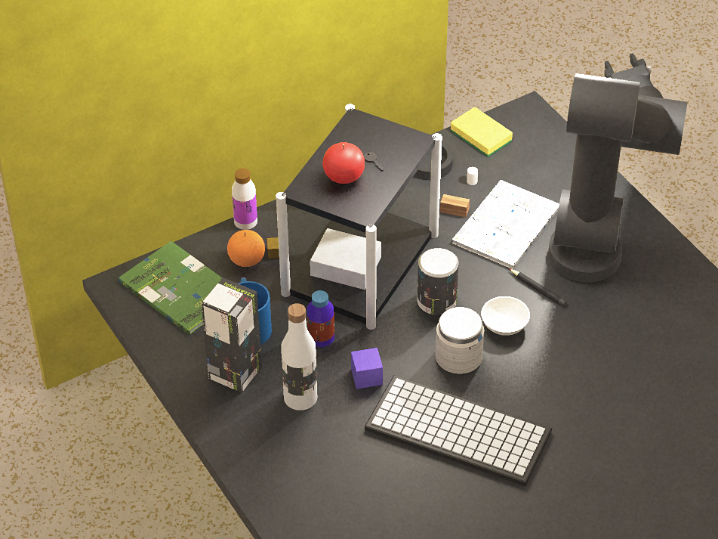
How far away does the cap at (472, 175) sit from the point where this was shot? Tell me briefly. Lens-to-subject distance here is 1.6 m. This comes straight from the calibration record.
1.6 m, as you mentioned.
